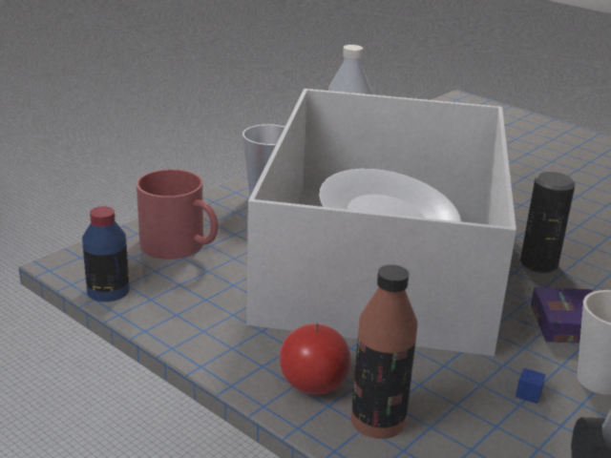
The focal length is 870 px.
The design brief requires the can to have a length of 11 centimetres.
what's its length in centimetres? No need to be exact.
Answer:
about 14 centimetres
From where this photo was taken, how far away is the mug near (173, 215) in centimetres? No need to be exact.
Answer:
about 117 centimetres
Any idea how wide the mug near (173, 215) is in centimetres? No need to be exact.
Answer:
about 11 centimetres
